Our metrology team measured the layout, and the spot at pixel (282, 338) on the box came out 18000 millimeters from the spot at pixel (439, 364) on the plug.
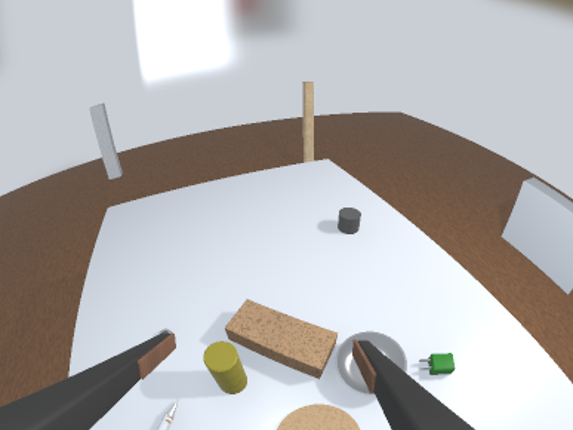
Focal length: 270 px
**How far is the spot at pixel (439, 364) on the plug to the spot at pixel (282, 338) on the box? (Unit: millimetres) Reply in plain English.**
About 215 millimeters, going by the photo. Is 18000 millimeters a typo?

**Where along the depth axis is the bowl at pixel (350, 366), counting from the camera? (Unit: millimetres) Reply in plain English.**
Somewhere near 310 millimeters.

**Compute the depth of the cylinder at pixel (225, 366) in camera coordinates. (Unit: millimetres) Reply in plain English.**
248 millimeters.

